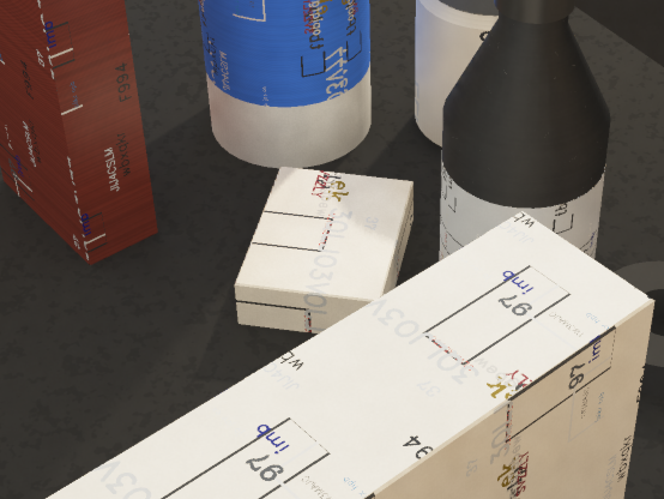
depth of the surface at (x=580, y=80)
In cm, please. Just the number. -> 54.8
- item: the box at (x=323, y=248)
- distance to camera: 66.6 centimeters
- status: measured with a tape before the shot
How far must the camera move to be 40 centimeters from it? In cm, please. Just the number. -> 26.6
